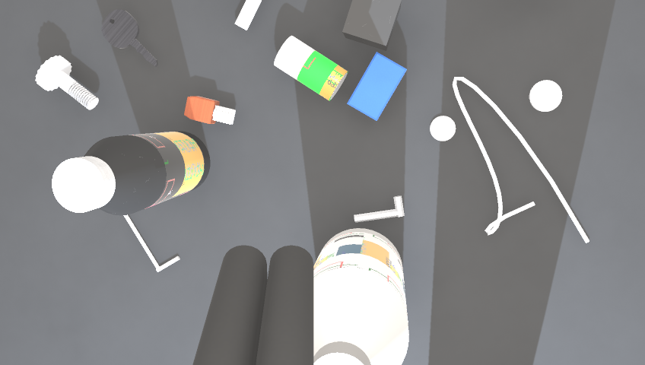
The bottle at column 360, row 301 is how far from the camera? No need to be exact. 30 cm
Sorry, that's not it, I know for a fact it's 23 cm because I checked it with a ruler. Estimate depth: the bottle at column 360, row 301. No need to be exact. 23 cm
